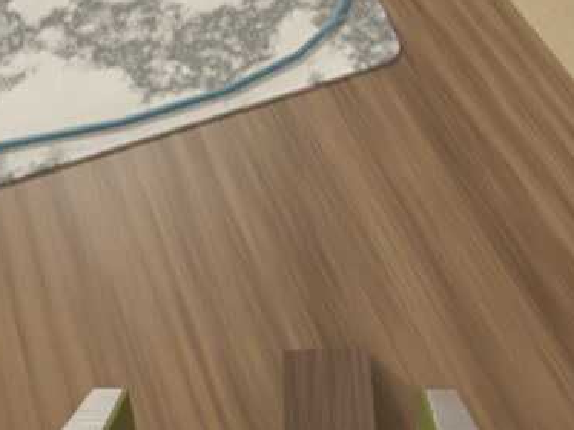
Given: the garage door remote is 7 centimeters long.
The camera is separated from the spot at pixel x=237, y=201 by 22 centimeters.
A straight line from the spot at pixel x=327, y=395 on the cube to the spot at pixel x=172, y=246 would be 10 centimeters long.
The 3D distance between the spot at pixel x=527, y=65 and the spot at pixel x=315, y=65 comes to 10 centimeters.
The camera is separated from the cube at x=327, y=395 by 16 centimeters.
